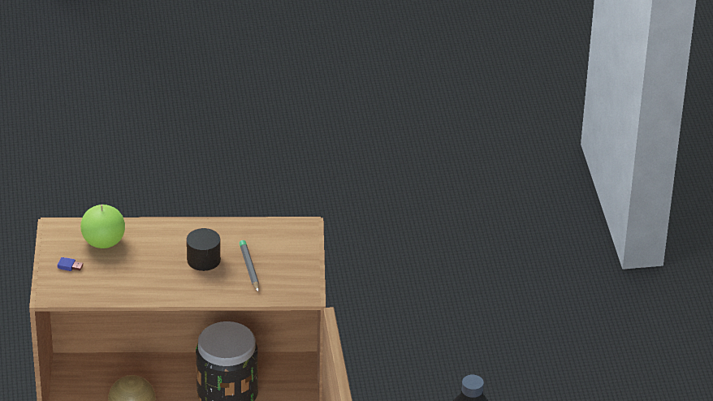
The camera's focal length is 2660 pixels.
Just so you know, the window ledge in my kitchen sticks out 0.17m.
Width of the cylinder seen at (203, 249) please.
0.04m
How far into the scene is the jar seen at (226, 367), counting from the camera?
3.71m
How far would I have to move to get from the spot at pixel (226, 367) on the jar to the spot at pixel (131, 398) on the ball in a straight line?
0.14m
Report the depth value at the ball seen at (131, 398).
3.7m
